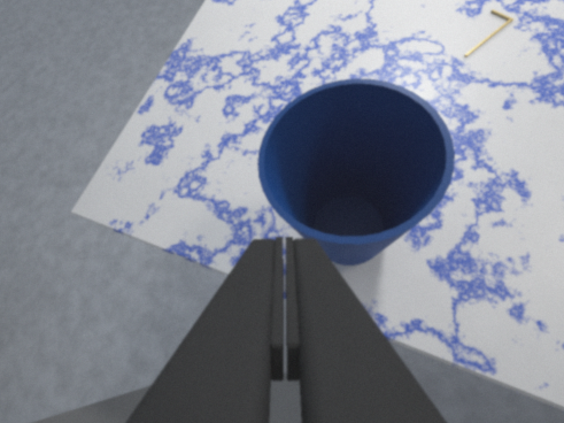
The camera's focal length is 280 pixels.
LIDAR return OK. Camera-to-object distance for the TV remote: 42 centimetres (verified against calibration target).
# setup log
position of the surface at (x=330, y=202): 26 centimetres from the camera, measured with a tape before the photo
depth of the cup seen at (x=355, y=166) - 21.8 centimetres
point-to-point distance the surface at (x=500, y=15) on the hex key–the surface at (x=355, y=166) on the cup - 26 centimetres
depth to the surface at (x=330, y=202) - 26 centimetres
